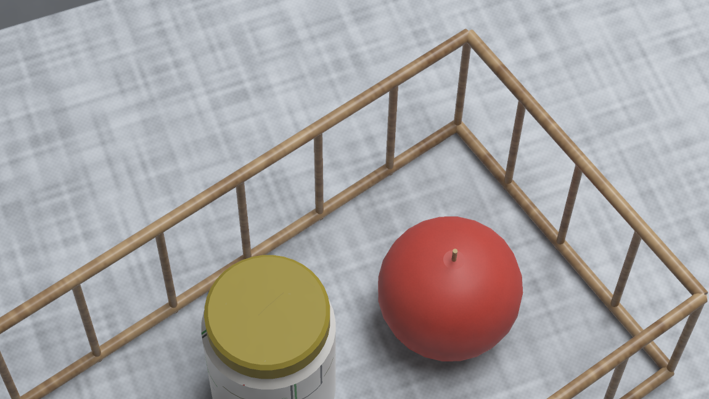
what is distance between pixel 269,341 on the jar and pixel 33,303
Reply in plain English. It's about 11.6 cm.
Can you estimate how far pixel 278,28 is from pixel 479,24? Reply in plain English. Around 12 cm.
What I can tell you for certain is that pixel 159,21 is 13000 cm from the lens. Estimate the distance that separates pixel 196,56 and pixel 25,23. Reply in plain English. Around 10.5 cm, point to point.
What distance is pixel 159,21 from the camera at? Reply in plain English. It looks closer to 104.9 cm, so I'd double-check that 13000 cm.
